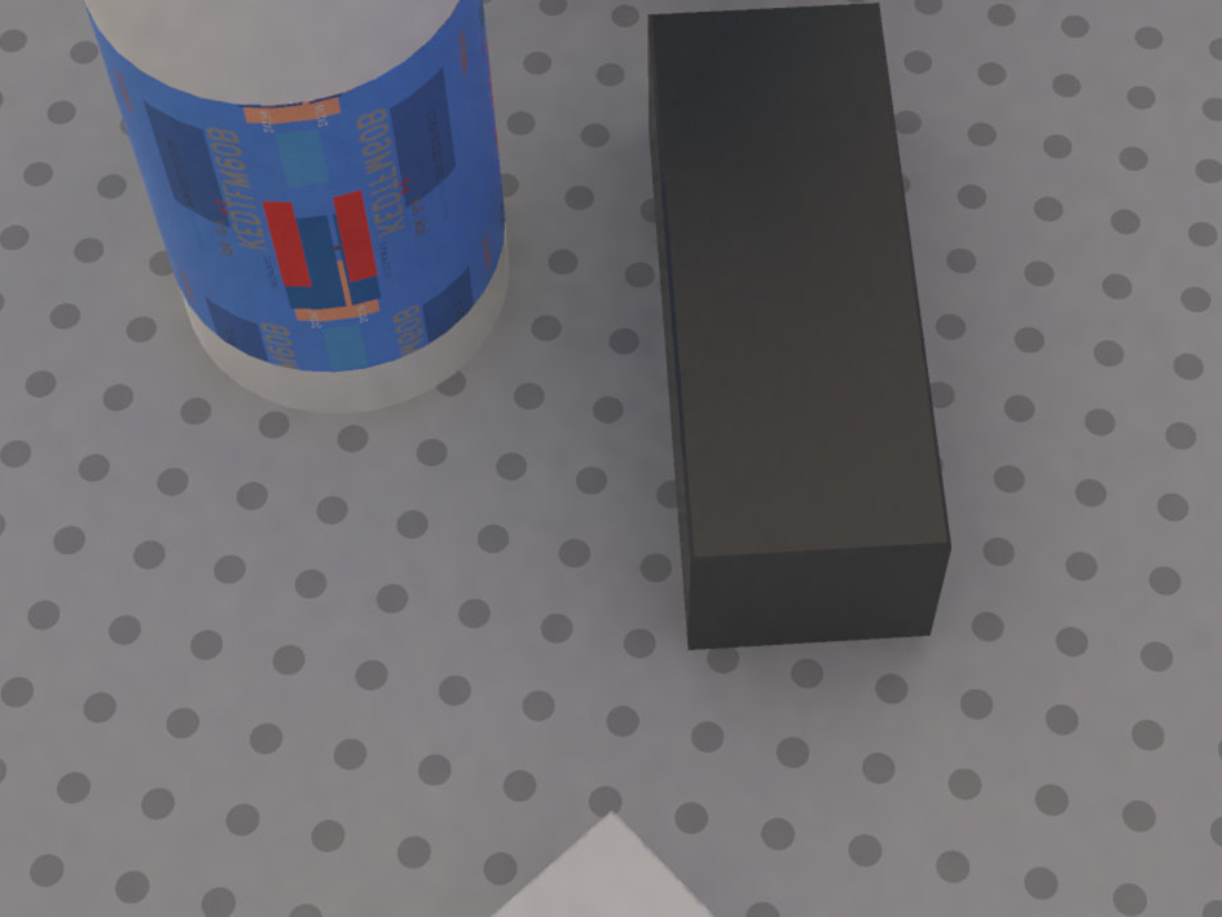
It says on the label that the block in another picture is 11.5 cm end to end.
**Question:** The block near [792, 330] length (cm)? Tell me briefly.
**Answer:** Probably 11.1 cm.

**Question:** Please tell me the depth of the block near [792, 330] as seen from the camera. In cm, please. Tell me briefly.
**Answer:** Looks like 39.8 cm.

